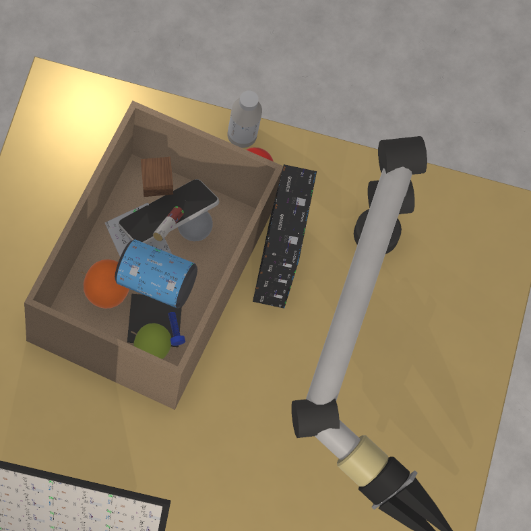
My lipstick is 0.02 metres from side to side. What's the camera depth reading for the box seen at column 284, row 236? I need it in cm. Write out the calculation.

True size ≈ 5.5 cm
Endpoints: (266, 232), (302, 240)
Size in the image = √((302 - 266)² + (240 - 232)²) = 37 px
Focal length ≈ 1850 px
Distance = focal length · true size / size in the image = 1850 · 5.5 / 37 = 275.0 cm
